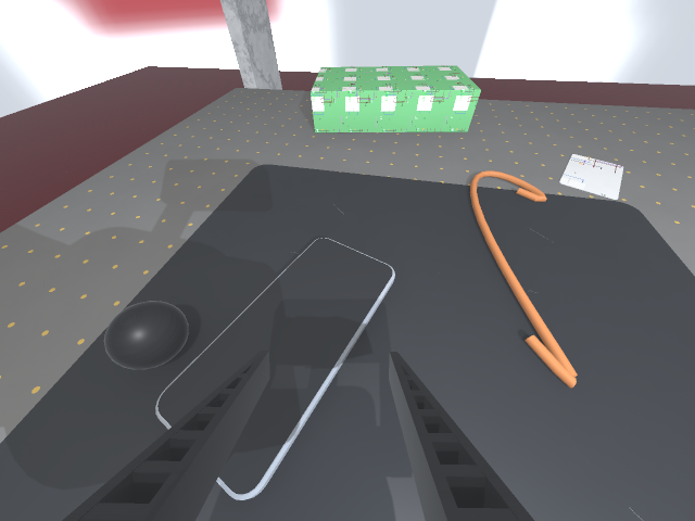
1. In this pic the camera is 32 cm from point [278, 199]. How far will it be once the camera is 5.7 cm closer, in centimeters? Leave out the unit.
26.3
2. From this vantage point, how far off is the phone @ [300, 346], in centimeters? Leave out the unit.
18.4
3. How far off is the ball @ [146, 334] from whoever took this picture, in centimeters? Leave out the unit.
15.9
